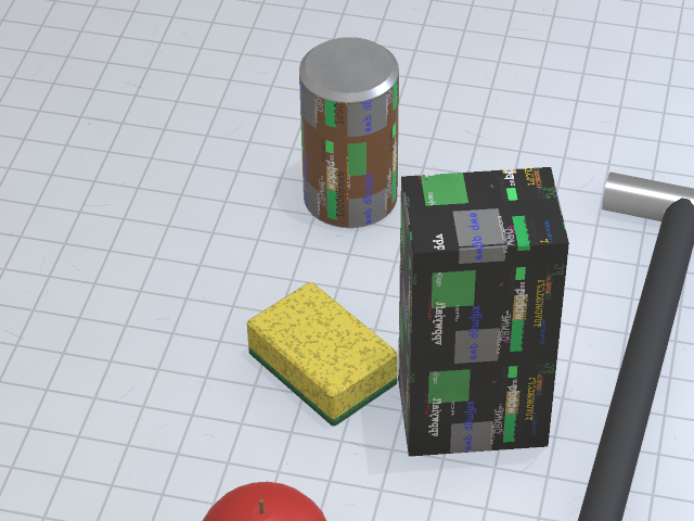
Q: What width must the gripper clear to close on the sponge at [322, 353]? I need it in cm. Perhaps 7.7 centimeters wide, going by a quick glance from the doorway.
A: approx. 6.2 centimeters
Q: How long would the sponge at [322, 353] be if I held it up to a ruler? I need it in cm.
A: approx. 9 centimeters
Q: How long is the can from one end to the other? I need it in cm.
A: approx. 13.2 centimeters
